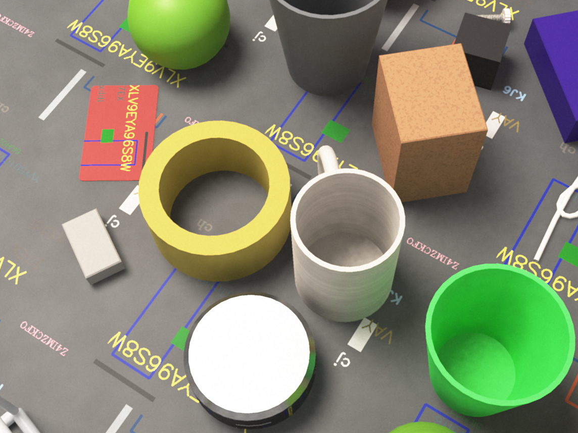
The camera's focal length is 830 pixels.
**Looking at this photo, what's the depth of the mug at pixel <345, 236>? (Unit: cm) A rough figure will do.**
59 cm

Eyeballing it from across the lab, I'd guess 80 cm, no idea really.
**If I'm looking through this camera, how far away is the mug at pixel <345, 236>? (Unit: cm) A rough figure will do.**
59 cm

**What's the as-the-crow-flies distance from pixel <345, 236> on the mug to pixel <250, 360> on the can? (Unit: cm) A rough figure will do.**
12 cm

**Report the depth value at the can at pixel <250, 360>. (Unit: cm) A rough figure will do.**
52 cm

